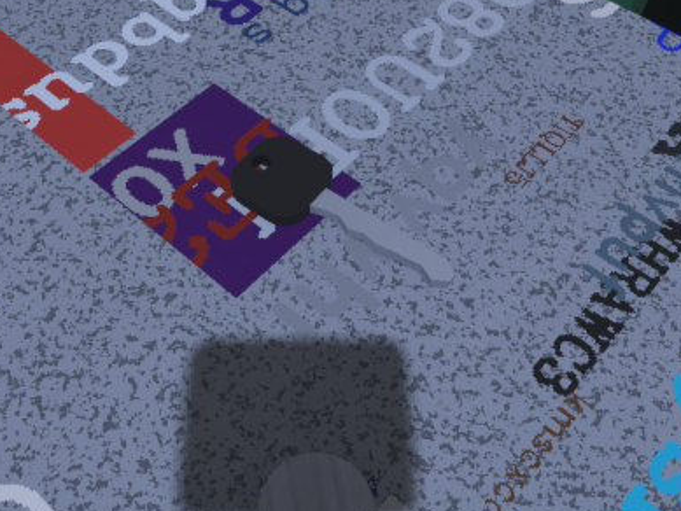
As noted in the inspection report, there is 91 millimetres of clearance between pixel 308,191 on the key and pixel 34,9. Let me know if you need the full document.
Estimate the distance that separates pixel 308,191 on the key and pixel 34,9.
I get 91 millimetres.

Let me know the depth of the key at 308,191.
Depth: 148 millimetres.

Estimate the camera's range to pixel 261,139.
It's 159 millimetres away.

